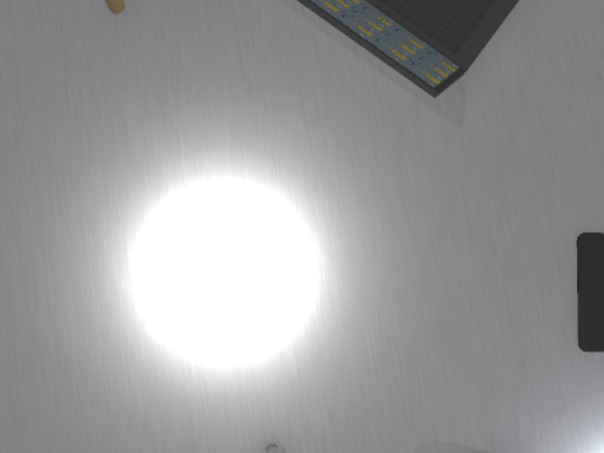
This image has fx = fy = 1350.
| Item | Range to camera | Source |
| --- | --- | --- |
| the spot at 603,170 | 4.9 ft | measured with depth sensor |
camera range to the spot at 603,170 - 4.9 ft.
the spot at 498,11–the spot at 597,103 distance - 0.5 ft.
